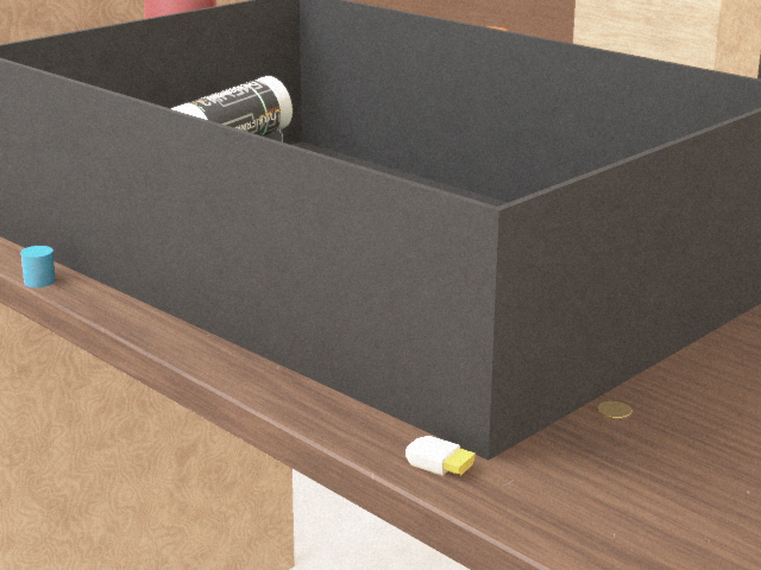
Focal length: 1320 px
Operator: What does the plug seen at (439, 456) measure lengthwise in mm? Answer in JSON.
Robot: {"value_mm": 42}
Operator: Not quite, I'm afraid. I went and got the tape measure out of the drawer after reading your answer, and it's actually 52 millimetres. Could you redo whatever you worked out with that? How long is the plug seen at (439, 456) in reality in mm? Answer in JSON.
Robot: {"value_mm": 52}
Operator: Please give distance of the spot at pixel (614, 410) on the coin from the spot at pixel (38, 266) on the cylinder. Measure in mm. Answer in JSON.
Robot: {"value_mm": 619}
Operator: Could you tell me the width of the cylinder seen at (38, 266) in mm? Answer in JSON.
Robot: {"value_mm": 31}
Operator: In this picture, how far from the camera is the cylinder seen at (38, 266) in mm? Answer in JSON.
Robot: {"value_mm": 1377}
